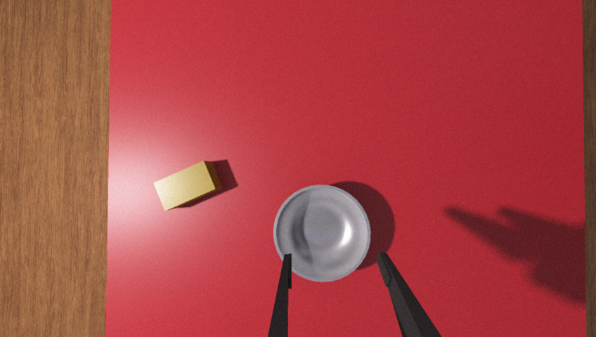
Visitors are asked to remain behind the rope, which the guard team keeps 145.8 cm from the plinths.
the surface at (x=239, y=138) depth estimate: 29.2 cm
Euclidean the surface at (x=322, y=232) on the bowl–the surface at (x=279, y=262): 6.1 cm
